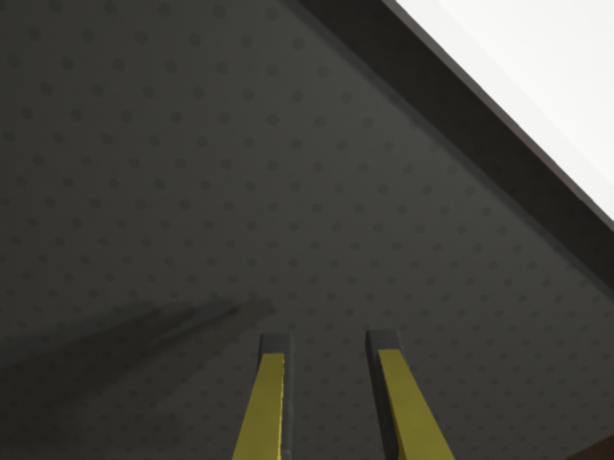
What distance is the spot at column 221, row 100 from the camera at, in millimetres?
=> around 151 mm
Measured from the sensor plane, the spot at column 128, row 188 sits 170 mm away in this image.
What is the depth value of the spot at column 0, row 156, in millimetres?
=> around 163 mm
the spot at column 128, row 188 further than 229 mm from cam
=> no
